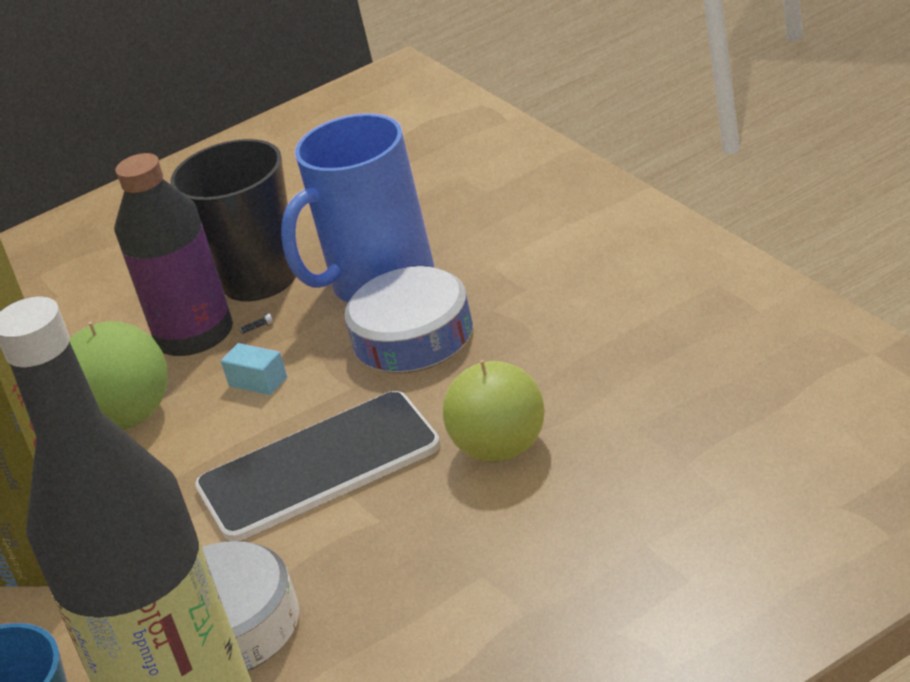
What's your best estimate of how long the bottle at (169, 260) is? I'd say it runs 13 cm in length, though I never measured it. ~15 cm.
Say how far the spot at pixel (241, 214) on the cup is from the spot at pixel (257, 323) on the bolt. ~8 cm.
